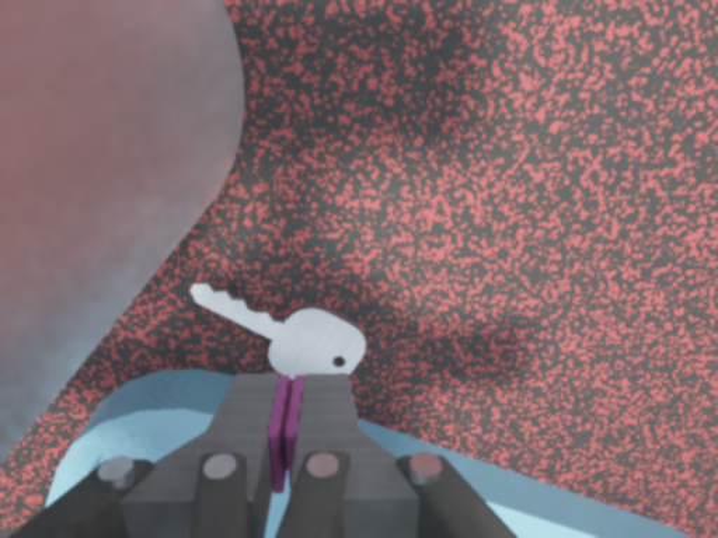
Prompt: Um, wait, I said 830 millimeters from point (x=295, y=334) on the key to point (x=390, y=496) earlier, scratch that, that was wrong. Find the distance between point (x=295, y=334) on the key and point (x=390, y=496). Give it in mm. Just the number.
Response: 70

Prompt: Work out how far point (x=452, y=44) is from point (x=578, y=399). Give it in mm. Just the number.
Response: 114

